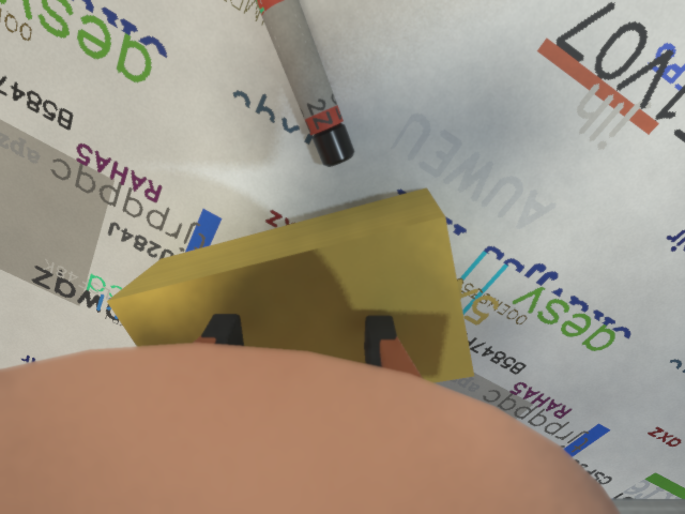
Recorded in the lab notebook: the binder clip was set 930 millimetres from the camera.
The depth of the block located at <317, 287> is 87 millimetres.
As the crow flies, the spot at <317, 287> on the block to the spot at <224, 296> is 25 millimetres.
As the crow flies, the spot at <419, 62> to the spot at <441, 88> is 9 millimetres.
